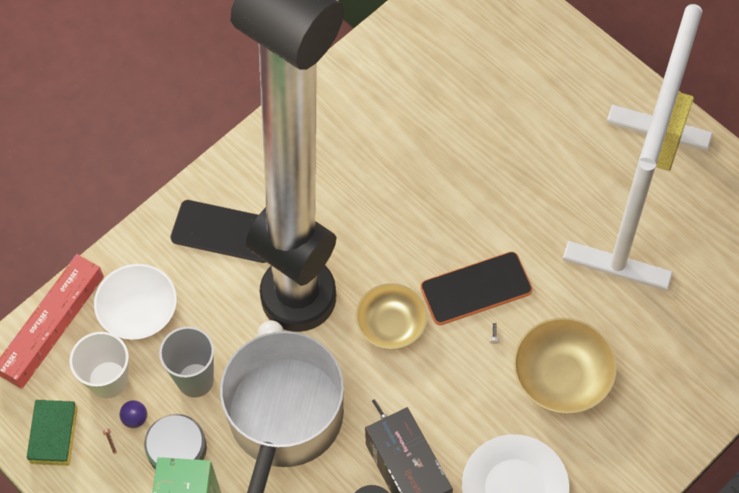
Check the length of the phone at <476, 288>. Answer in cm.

15 centimeters

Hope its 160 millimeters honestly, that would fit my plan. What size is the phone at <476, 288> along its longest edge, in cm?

15 centimeters

